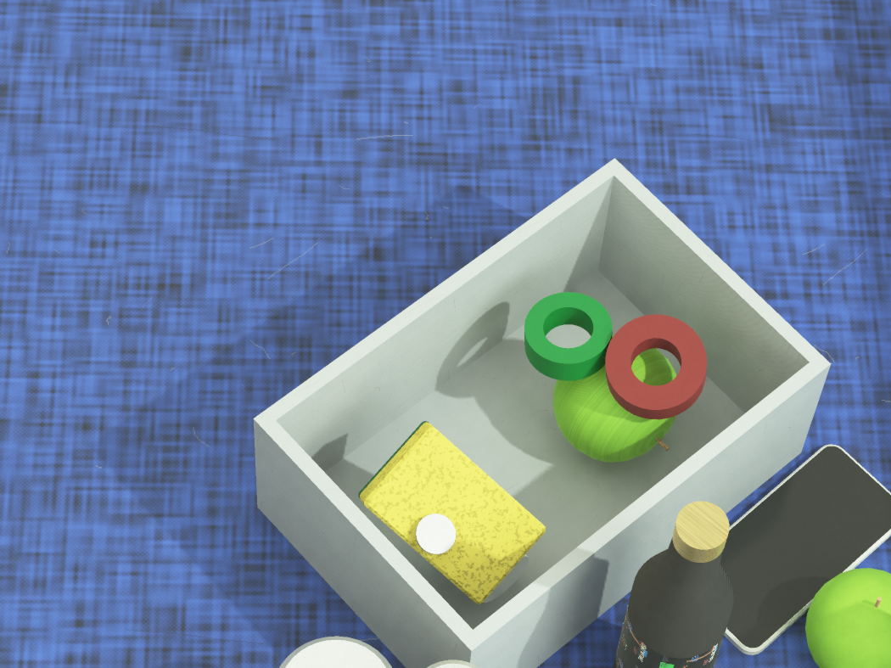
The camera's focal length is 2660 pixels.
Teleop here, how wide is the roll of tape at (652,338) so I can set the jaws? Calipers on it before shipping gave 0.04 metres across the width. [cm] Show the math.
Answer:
True size = 4.0 cm (your figure)
There's nothing to calculate: the width is 4.0 cm.
